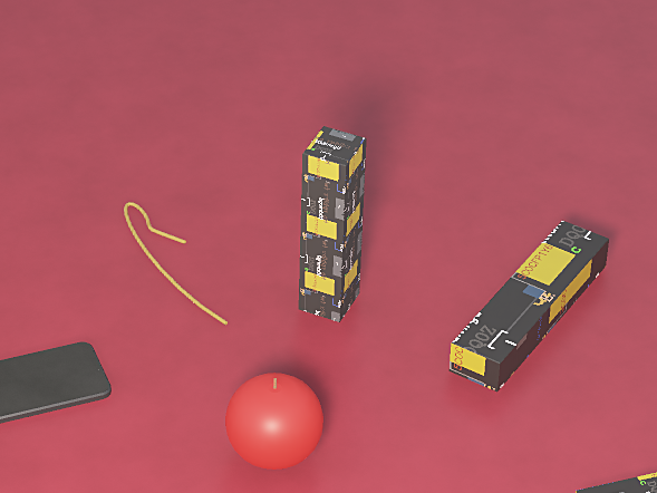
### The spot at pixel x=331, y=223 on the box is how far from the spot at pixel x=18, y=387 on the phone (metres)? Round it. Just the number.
0.3

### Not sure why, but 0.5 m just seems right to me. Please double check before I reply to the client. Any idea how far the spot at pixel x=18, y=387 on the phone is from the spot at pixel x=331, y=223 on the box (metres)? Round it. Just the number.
0.3

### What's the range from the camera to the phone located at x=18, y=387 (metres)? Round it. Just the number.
2.3

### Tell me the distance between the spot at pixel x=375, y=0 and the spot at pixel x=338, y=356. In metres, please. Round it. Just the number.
0.6

